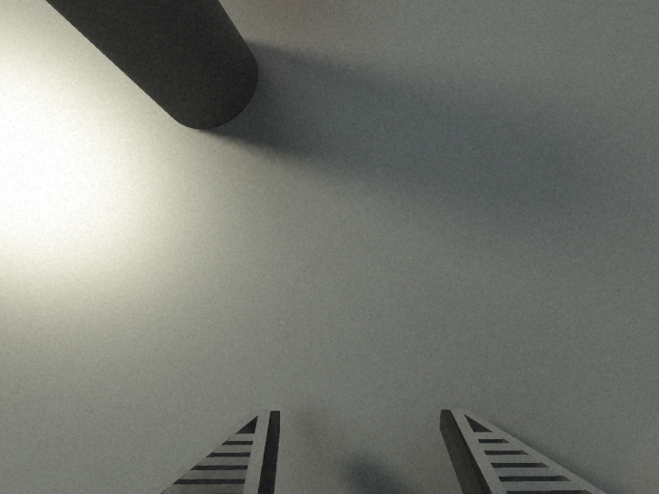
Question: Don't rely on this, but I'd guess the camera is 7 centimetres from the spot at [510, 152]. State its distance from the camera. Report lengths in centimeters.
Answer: 14 centimetres.

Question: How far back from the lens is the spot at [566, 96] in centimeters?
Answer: 14 centimetres.

